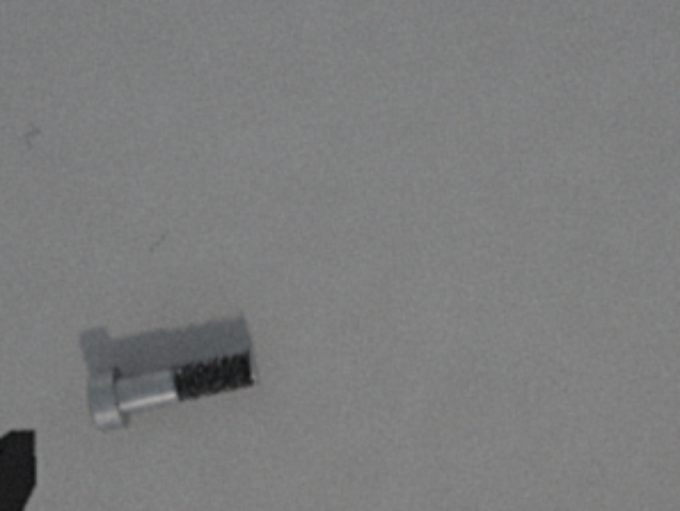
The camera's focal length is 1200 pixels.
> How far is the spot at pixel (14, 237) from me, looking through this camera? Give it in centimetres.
~30.5 cm
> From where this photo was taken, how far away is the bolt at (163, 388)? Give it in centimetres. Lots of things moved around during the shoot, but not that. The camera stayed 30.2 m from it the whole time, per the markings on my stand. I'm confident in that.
30.2 m can't be right. It looks like about 30.2 cm.
